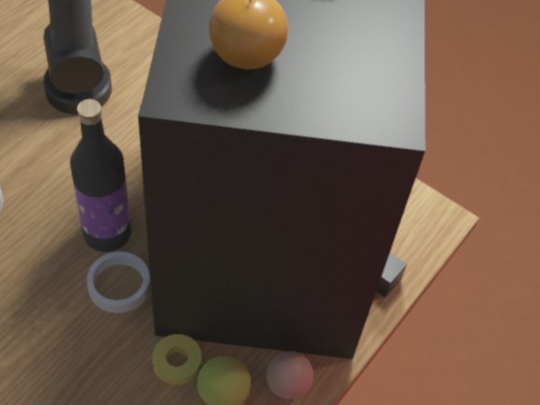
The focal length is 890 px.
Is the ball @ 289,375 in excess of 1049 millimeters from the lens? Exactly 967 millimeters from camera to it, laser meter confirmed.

No.

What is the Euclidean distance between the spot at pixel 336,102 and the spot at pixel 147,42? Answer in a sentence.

I get 629 millimeters.

